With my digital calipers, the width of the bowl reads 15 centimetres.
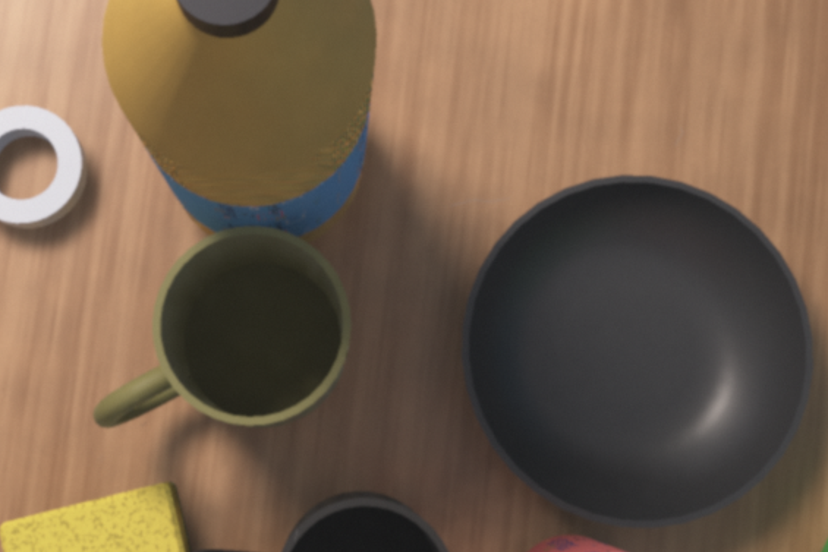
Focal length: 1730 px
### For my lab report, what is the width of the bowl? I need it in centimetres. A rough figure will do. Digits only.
15

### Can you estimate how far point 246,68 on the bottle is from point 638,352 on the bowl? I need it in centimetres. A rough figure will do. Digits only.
33

